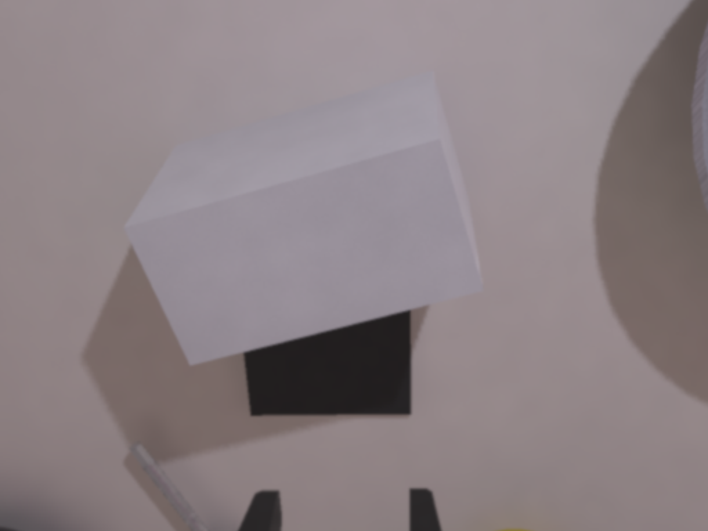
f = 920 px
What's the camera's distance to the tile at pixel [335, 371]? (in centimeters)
37 centimeters.

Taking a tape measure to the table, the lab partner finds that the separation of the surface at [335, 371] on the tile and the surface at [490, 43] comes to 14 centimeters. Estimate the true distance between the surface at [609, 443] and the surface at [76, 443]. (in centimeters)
22 centimeters

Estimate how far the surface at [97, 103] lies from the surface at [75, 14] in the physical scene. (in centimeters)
3 centimeters

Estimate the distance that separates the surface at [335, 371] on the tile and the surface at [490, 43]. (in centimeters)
No need to estimate: it's 14 centimeters.

